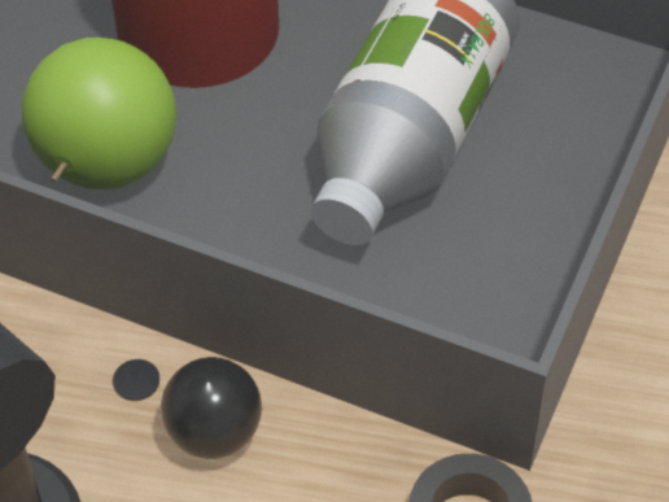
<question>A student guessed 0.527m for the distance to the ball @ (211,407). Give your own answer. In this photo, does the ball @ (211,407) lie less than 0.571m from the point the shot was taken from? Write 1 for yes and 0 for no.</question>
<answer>0</answer>
